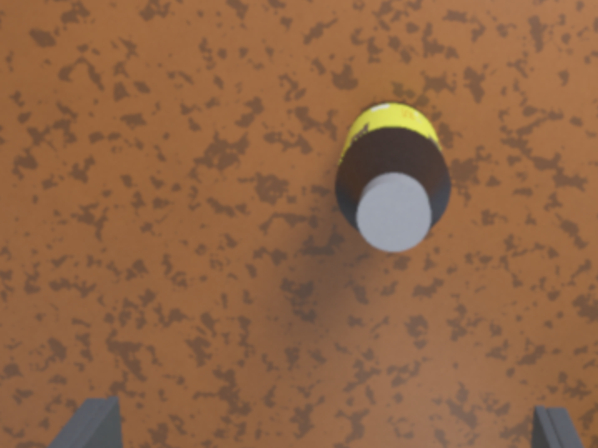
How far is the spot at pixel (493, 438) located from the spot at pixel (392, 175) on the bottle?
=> 271 mm
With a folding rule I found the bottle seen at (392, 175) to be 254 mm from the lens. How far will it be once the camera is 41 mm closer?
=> 213 mm
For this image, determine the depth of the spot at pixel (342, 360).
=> 433 mm
